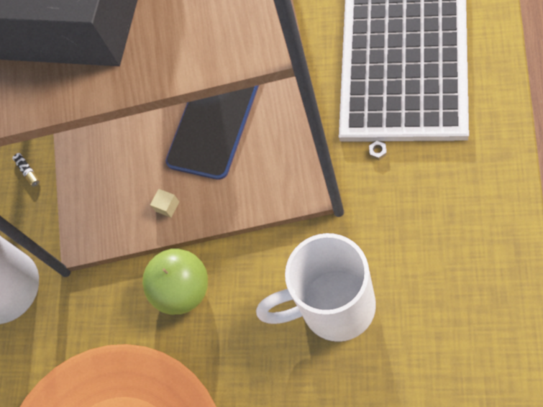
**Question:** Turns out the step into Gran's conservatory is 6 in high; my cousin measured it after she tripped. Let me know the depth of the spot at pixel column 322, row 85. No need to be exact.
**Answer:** I'd say 35 in.

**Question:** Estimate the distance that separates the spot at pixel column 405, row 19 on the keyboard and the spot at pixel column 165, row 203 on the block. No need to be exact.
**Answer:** I'd say 13 in.

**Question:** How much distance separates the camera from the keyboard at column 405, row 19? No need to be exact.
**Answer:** That's 35 in.

